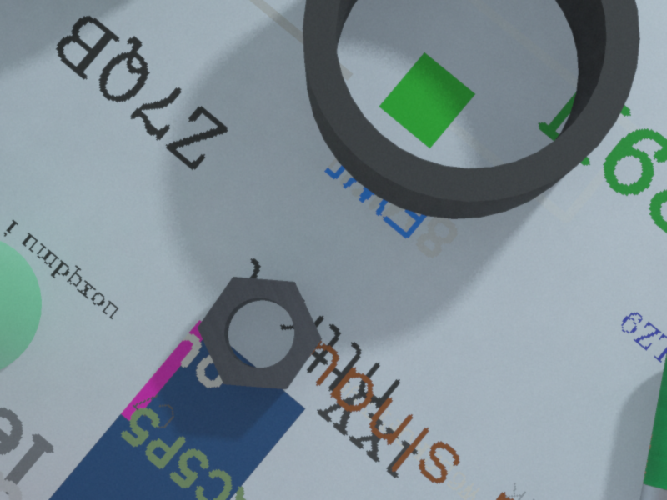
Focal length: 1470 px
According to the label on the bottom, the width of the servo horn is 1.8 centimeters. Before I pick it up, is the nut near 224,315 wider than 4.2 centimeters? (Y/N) N
